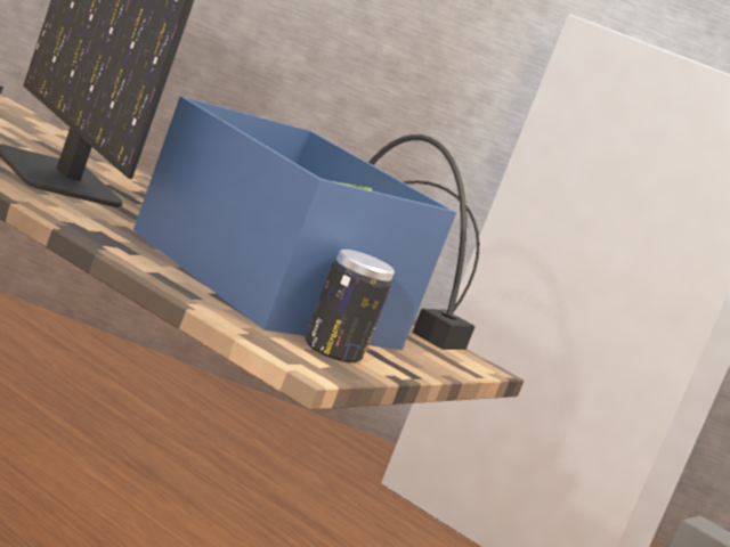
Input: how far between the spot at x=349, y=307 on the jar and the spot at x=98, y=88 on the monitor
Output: About 0.64m
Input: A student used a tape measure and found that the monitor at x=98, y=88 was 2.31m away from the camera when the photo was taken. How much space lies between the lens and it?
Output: 2.31m
